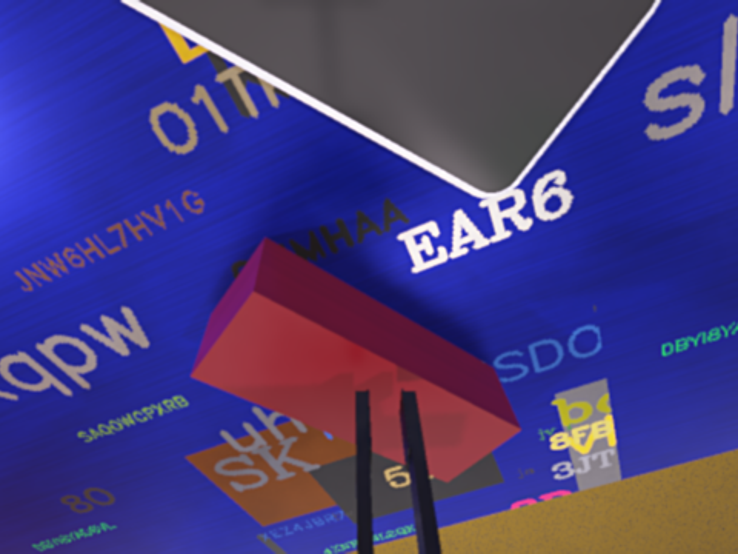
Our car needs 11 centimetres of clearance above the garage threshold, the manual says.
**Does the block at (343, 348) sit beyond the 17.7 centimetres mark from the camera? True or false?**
False

